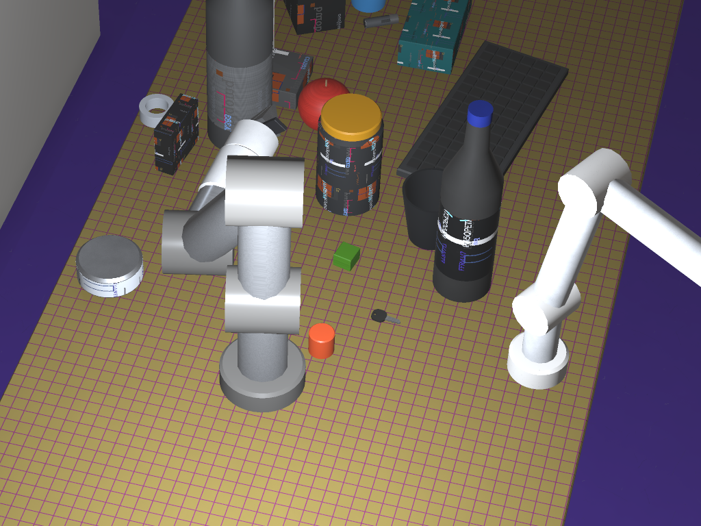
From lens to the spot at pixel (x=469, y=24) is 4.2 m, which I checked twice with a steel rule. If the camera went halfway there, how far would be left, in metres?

2.1 m.

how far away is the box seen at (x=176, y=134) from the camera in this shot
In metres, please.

3.83 m.

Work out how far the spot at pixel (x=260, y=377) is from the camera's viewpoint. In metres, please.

3.48 m.

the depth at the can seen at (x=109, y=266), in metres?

3.66 m.

